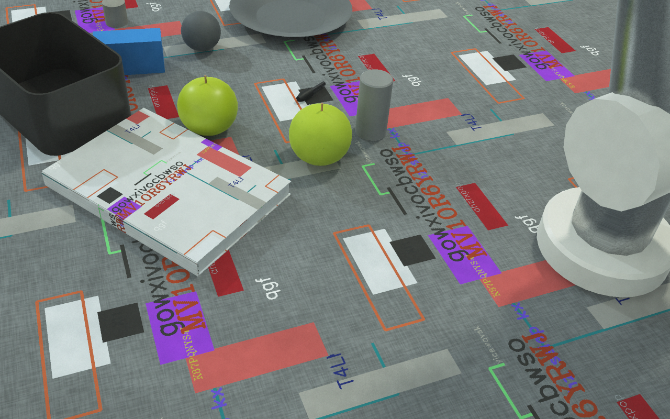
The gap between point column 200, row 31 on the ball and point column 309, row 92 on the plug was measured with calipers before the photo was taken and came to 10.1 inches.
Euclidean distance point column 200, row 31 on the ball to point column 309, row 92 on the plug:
10.1 inches.
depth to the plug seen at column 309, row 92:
52.6 inches.
